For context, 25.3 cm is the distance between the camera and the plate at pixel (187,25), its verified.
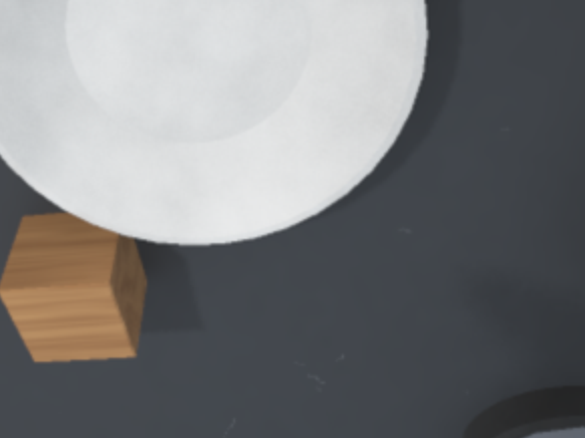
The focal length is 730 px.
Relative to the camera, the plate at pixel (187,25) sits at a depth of 25.3 cm.
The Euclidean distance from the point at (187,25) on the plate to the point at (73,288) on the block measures 10.8 cm.
